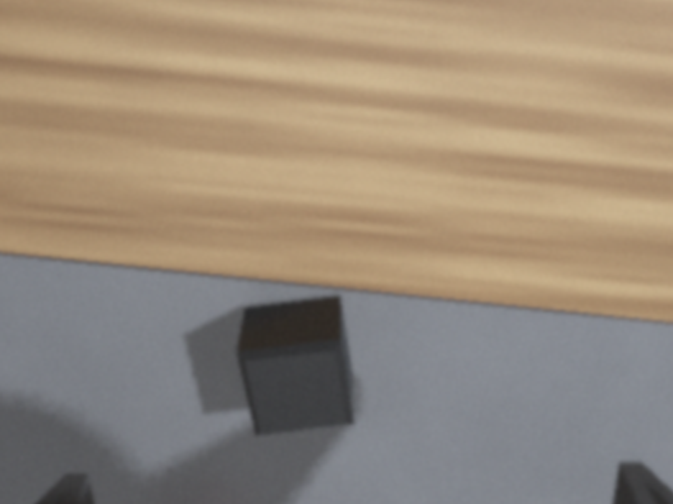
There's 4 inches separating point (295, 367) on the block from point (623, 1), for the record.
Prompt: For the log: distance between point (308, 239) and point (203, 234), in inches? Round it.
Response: 1 inch

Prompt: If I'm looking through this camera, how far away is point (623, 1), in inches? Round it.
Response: 7 inches

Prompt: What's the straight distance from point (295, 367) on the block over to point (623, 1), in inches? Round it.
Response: 4 inches

